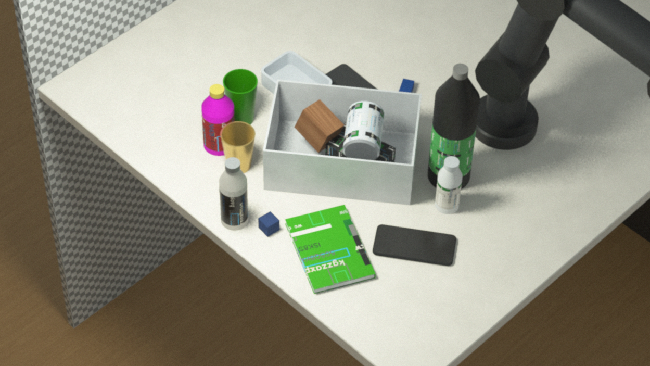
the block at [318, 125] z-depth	3.3 meters.
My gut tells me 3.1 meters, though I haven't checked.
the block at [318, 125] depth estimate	3.3 meters.
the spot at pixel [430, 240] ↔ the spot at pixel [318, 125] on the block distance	0.3 meters.
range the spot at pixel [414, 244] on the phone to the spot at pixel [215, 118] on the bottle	0.5 meters.
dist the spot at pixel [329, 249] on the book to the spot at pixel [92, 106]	0.6 meters.
